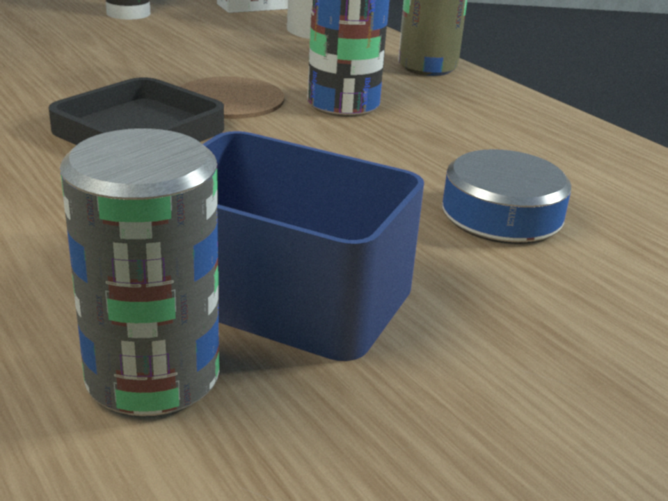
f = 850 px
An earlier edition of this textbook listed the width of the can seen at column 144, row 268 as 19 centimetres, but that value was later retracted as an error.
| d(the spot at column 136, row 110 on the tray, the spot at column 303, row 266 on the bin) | 36 centimetres. |
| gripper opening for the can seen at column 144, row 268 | 6 centimetres. |
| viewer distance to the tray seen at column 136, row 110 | 73 centimetres. |
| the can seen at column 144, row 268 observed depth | 36 centimetres. |
